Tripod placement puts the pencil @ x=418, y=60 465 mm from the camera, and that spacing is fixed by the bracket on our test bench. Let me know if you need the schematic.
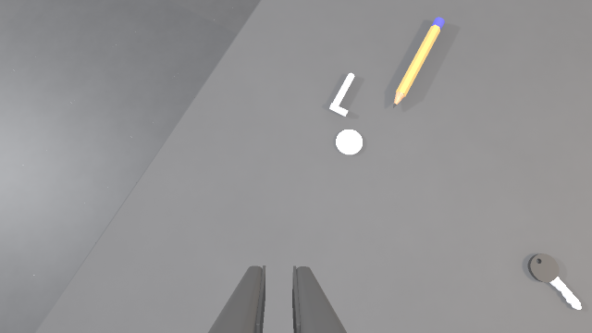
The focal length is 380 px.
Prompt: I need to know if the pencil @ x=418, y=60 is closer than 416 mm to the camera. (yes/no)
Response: No

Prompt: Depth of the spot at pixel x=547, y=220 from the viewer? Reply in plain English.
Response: Depth: 425 mm.

